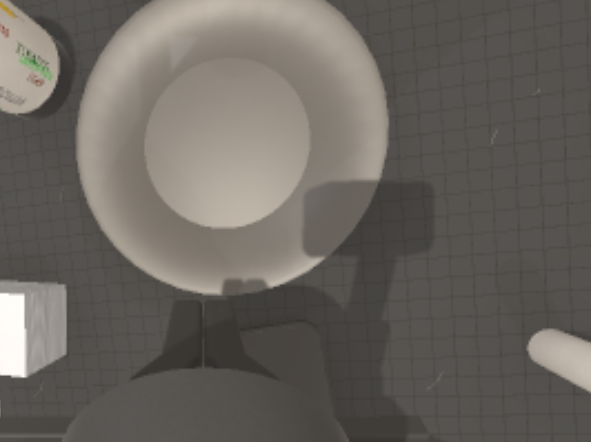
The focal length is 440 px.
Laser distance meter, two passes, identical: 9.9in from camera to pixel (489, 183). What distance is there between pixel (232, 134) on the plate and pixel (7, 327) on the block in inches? About 6.2in.
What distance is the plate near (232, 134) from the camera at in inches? About 9.6in.
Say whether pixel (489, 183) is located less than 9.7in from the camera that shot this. No.
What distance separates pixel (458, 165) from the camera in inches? About 9.9in.
